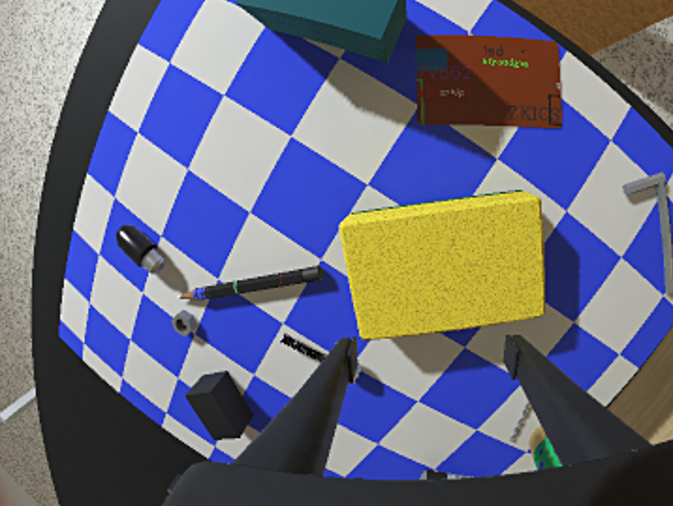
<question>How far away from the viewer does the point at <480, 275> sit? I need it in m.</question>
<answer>Roughly 0.179 m</answer>
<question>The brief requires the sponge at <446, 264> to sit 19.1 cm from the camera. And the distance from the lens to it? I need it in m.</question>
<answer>Roughly 0.181 m</answer>
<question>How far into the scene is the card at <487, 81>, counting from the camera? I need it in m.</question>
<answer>Roughly 0.179 m</answer>
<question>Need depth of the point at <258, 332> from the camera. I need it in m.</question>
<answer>Roughly 0.252 m</answer>
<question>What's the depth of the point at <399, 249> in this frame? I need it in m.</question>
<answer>Roughly 0.184 m</answer>
